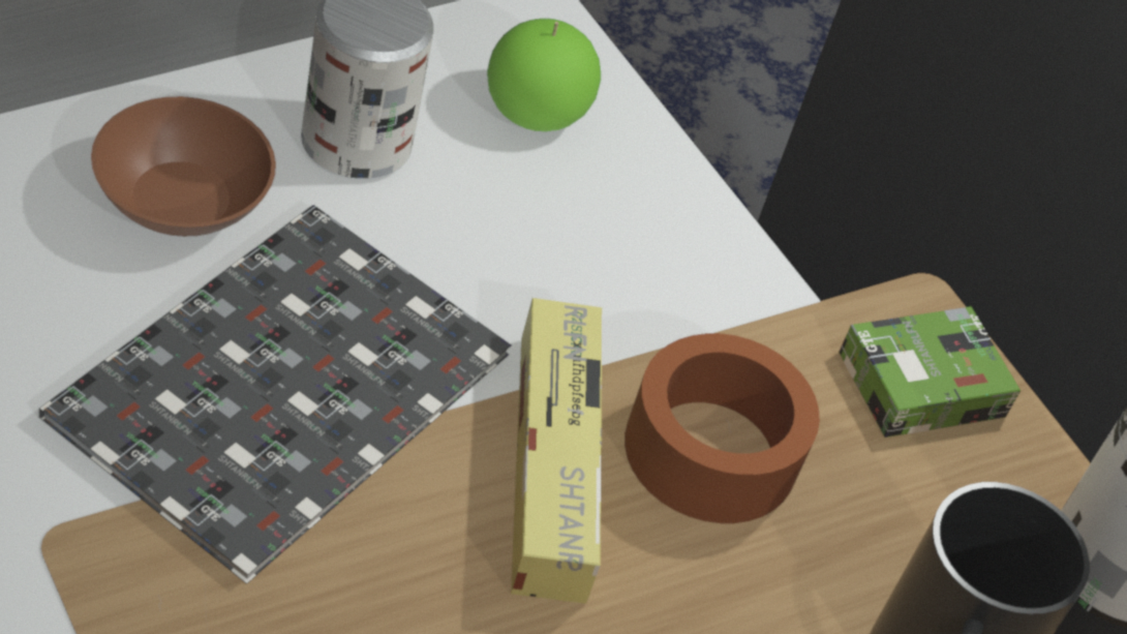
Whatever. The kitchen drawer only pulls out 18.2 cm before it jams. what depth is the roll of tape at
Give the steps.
Physical span ≈ 10.3 cm
Endpoints: (637, 393), (803, 463)
Span in pixels = sqrt((803 - 637)^2 + (463 - 393)^2) = 180 px
Focal length ≈ 2090 px
Depth = focal length * physical span / span in pixels = 2090 * 10.3 / 180 = 119.6 cm
